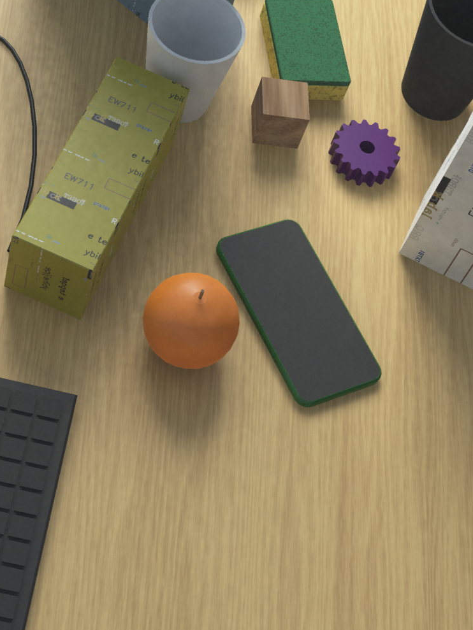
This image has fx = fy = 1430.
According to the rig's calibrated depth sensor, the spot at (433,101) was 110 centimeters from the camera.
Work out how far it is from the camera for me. 110 centimeters
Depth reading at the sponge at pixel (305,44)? 109.9 centimeters
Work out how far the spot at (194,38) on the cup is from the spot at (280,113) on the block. 8.6 centimeters
